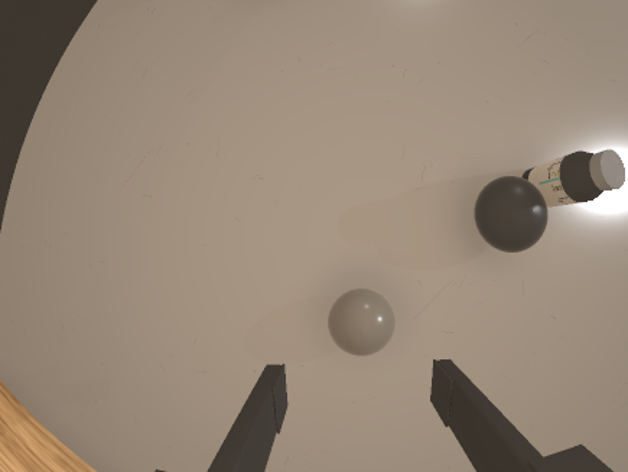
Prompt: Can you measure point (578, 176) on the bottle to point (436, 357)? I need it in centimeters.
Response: 20.6 centimeters

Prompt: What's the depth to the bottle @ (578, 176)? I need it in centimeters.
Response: 17.9 centimeters

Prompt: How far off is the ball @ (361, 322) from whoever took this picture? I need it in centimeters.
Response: 22.4 centimeters

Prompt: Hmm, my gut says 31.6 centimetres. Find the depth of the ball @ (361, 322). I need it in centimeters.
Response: 22.4 centimeters

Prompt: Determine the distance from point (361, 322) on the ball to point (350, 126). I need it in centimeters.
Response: 17.6 centimeters

